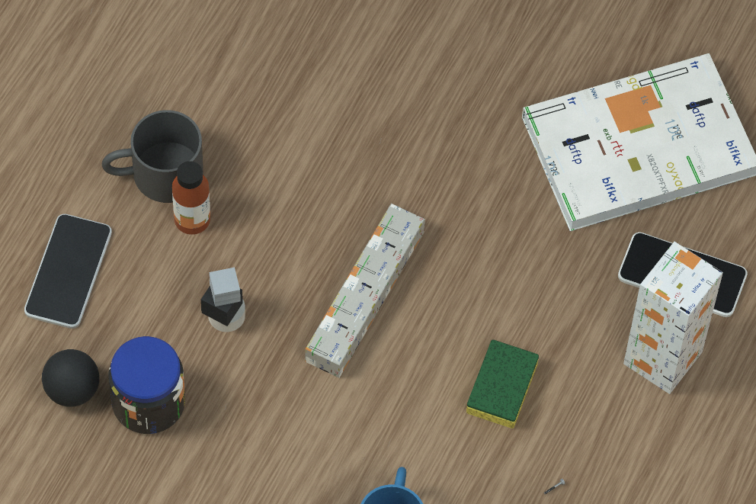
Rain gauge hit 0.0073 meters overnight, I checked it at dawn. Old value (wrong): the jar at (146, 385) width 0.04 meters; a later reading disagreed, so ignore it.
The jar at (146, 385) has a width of 0.08 meters.
